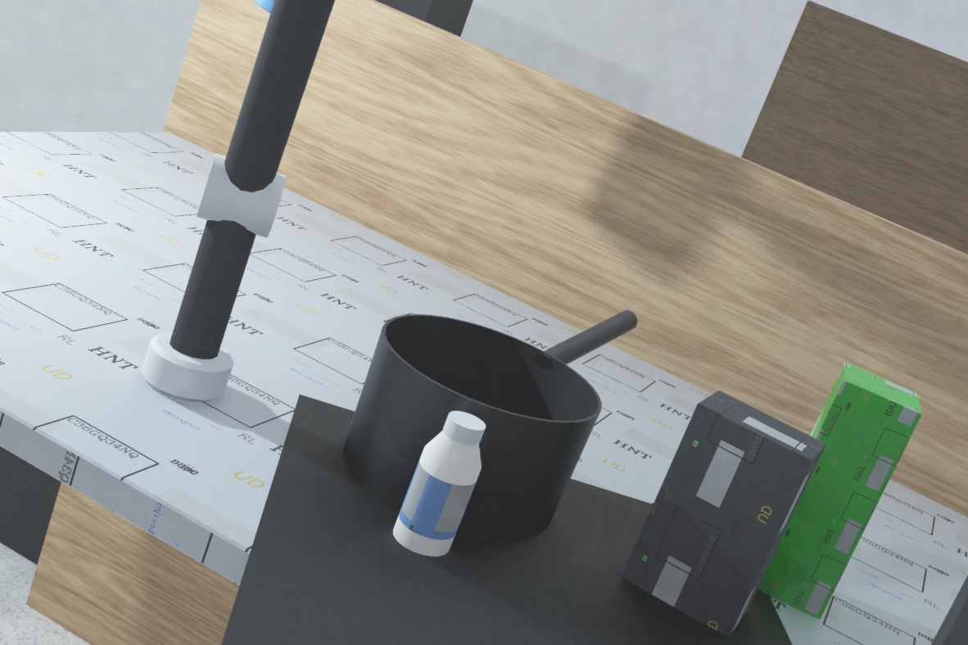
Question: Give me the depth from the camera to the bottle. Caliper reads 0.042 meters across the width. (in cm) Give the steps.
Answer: Actual span = 4.2 cm (from the question)
Opposite edges: (414, 472), (471, 494)
Span in the image = √((471 - 414)² + (494 - 472)²) = 61 px
Focal length ≈ 1220 px
Depth = focal length × actual span / span in the image = 1220 × 4.2 / 61 = 84.0 cm
